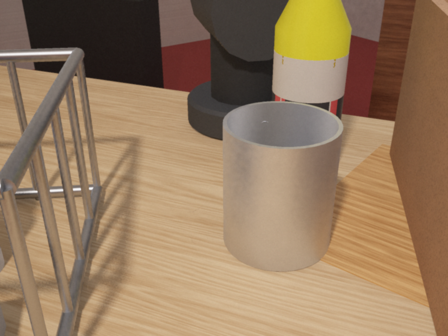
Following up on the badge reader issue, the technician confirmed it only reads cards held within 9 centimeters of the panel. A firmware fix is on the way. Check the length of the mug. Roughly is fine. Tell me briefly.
Roughly 13 centimeters at its longest.

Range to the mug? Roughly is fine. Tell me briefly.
I'd say 33 centimeters.

